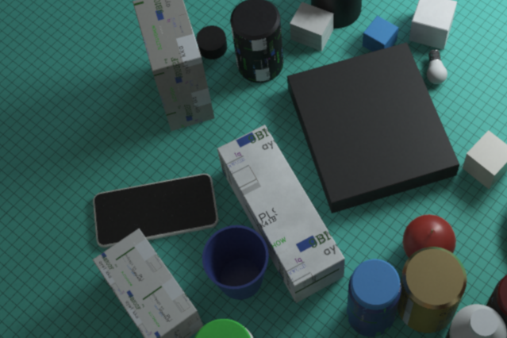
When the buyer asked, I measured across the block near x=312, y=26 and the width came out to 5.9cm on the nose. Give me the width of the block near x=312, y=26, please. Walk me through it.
Actual span ≈ 5.9 cm, as given
No estimate is needed, so the answer is 5.9 cm.
